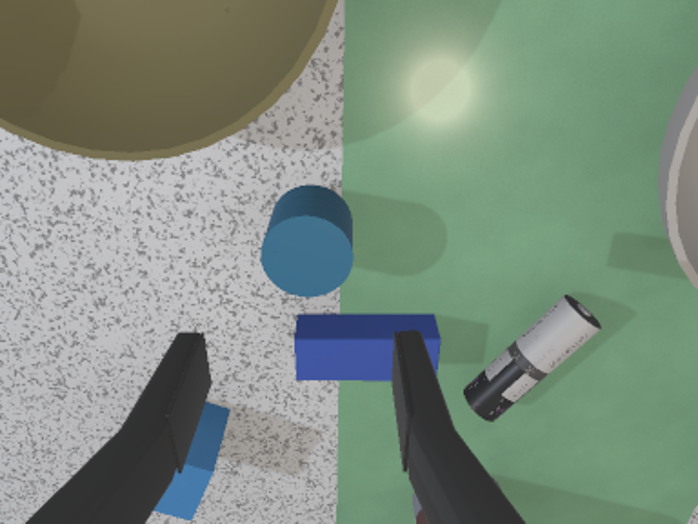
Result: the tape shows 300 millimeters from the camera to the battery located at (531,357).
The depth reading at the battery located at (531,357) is 300 millimeters.
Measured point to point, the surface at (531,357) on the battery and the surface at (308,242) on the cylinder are 153 millimeters apart.
